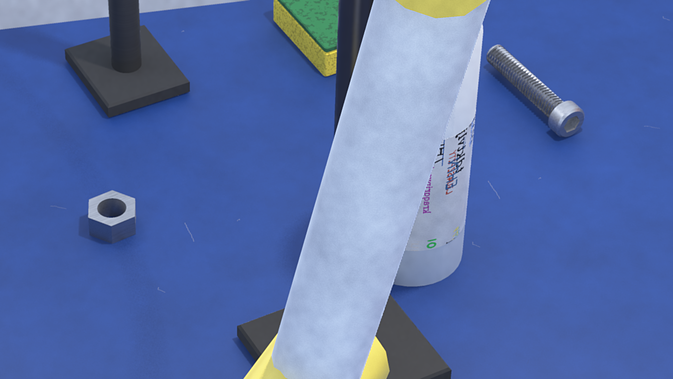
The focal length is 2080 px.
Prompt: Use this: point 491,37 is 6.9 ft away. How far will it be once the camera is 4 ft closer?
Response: 2.9 ft.

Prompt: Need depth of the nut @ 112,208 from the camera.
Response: 6.2 ft.

